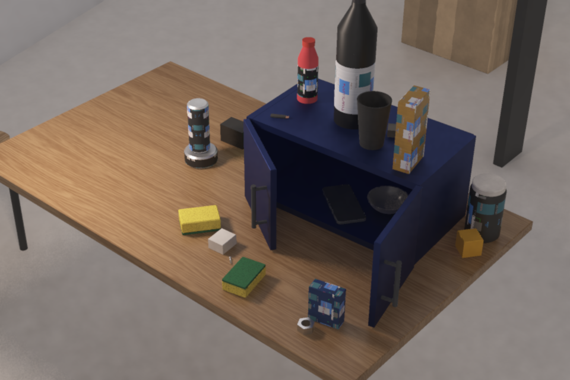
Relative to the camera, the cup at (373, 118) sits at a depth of 2.18 metres.
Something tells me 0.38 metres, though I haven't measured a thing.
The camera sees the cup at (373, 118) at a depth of 2.18 metres.
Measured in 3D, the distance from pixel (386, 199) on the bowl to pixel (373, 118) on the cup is 0.31 metres.
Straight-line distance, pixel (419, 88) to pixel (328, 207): 0.42 metres.
